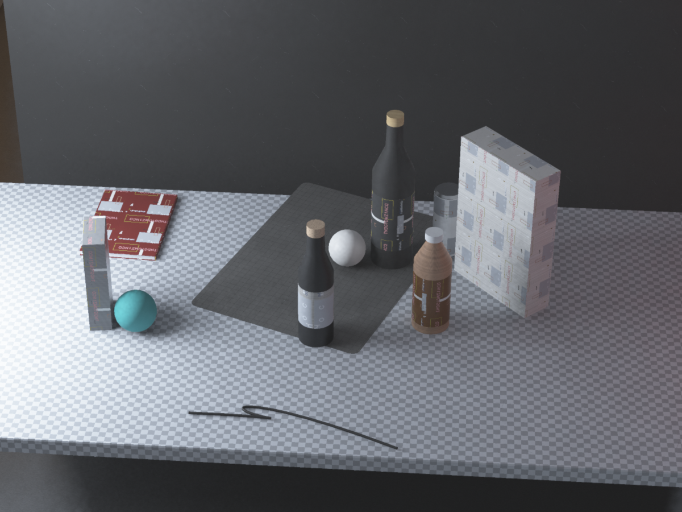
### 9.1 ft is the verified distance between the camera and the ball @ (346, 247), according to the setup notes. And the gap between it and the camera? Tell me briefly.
Depth: 9.1 ft.

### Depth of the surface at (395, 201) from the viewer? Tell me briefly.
That's 9 ft.

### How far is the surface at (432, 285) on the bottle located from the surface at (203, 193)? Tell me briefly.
Straight line: 1.8 ft.

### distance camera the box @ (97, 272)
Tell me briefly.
Depth: 8.6 ft.

